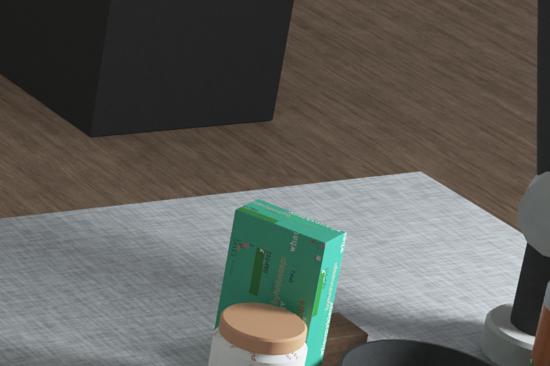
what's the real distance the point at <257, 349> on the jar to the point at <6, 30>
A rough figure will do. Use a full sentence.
The distance from the point at <257, 349> on the jar to the point at <6, 30> is 10 ft.
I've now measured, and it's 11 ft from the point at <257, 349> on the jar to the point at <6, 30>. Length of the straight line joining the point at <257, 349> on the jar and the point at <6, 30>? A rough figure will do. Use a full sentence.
The segment joining the point at <257, 349> on the jar and the point at <6, 30> has a length of 11 ft.
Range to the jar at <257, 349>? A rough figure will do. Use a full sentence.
The distance between the lens and the jar at <257, 349> is 7 ft.
